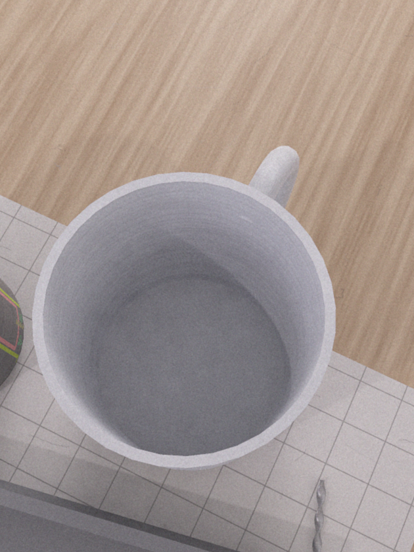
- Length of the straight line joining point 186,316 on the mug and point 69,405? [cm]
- Approximately 11.9 centimetres.
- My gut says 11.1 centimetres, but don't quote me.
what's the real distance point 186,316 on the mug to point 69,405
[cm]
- It comes to 11.9 centimetres.
